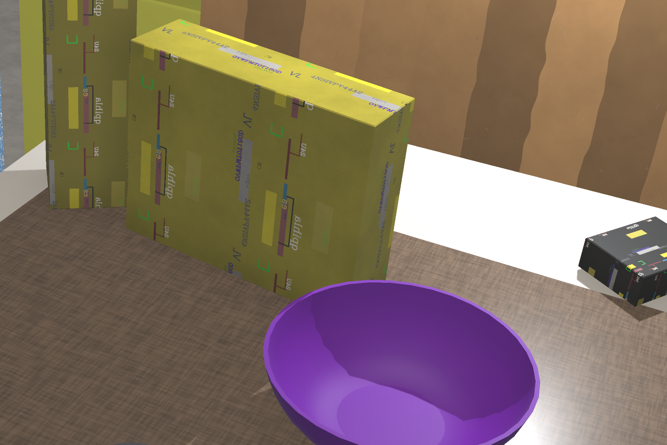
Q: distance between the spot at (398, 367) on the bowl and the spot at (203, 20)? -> 68 cm
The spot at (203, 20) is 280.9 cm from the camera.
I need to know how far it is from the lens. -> 280.9 cm
